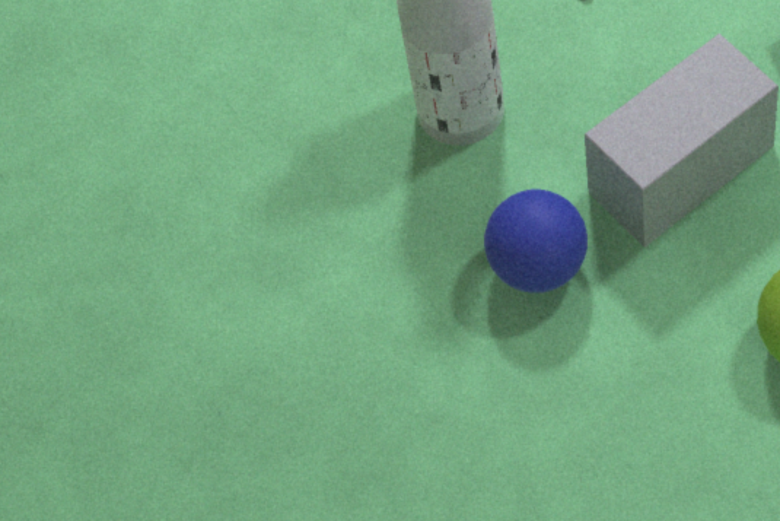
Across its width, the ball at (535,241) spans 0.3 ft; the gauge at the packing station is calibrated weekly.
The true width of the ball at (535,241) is 0.3 ft.
